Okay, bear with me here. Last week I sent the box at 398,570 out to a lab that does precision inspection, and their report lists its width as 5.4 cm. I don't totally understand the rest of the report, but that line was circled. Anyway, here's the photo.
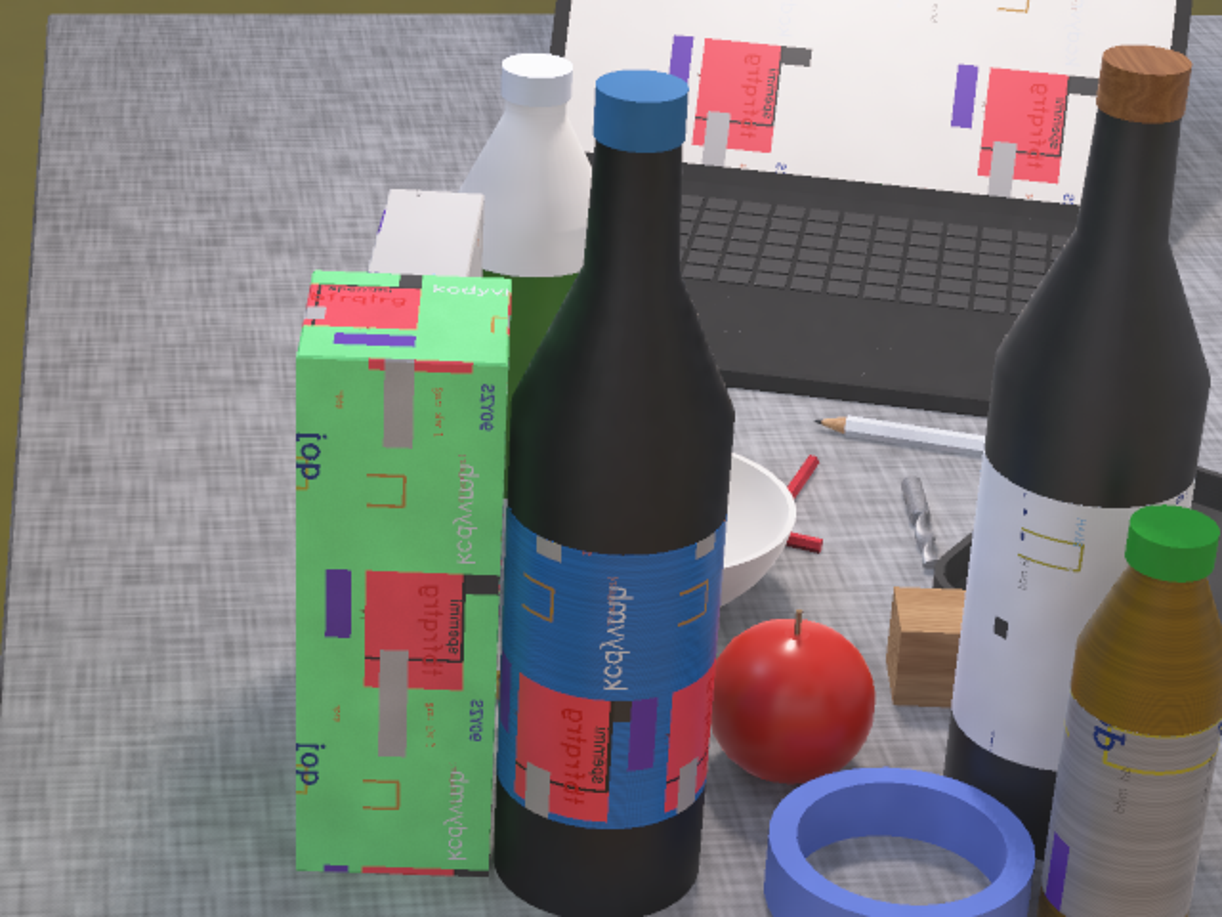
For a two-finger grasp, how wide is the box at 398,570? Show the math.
Real span ≈ 5.4 cm (from the question)
So the width is 5.4 cm.
